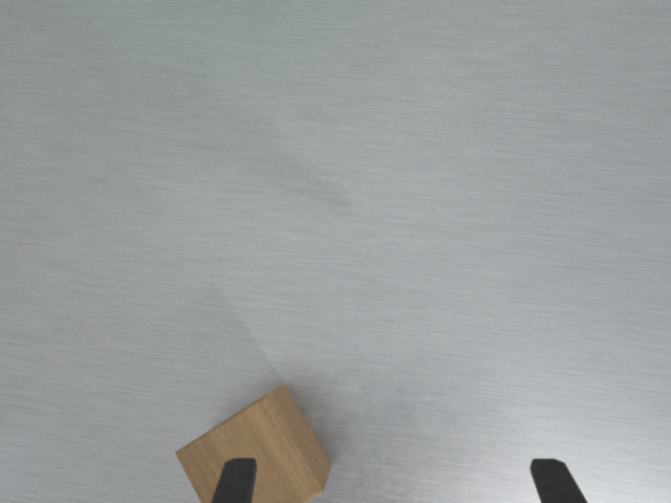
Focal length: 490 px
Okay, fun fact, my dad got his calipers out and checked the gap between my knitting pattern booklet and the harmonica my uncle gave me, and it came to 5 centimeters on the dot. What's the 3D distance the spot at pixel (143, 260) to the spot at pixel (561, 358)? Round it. roughly 16 centimeters
